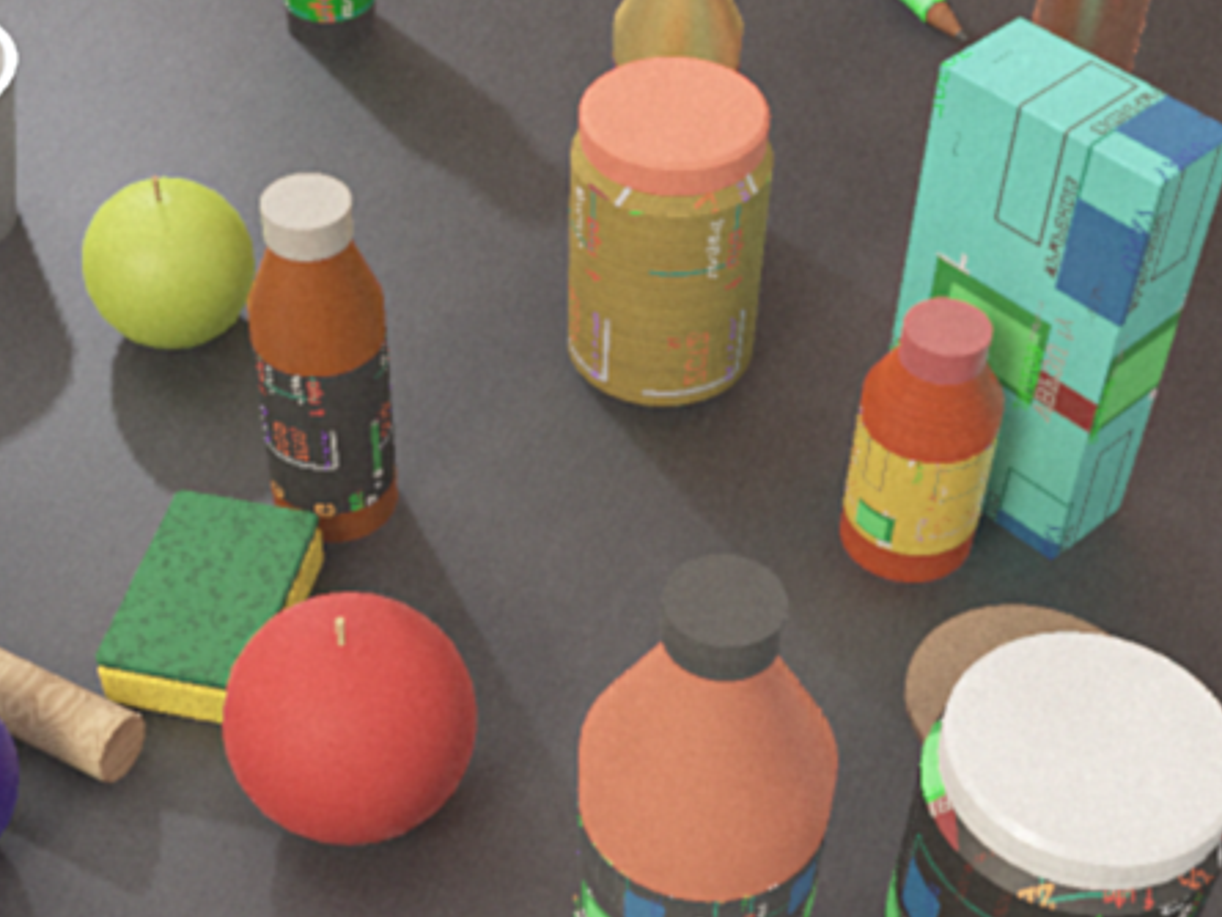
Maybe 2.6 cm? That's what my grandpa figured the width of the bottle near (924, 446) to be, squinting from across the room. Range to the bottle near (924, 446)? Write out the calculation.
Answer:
True size ≈ 4.8 cm
Endpoints: (858, 424), (992, 454)
Size in pixels = √((992 − 858)² + (454 − 424)²) = 137 px
Focal length ≈ 2030 px
Depth = focal length × true size ÷ size in pixels = 2030 × 4.8 ÷ 137 = 71.1 cm
